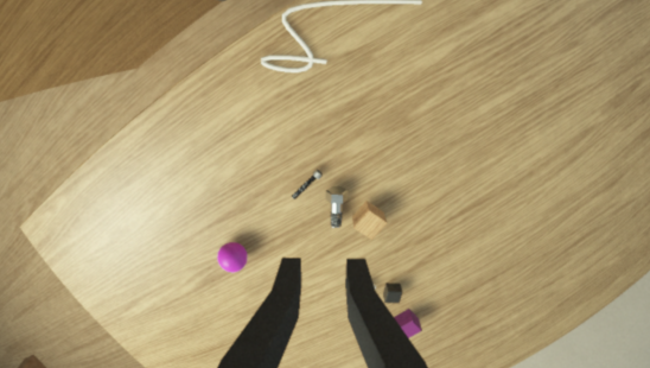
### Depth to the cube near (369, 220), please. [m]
~0.461 meters

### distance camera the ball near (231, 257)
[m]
~0.475 meters

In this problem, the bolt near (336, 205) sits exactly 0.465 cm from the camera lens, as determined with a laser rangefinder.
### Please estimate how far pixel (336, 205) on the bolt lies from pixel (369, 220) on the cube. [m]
~0.046 meters

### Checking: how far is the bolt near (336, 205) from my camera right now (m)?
Roughly 0.465 meters. The 0.465 cm figure must have the wrong number or unit.

